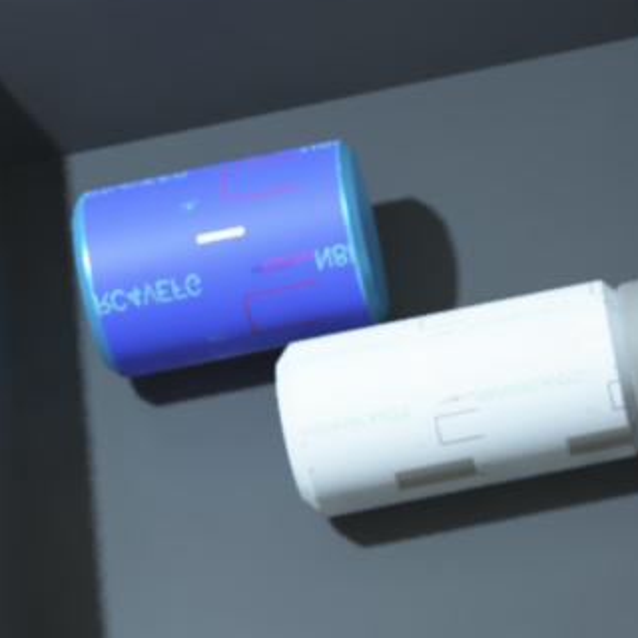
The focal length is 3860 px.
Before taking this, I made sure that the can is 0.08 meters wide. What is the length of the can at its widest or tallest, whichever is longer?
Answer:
0.13 meters
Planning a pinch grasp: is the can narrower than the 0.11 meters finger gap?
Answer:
yes
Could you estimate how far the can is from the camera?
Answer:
1.63 meters
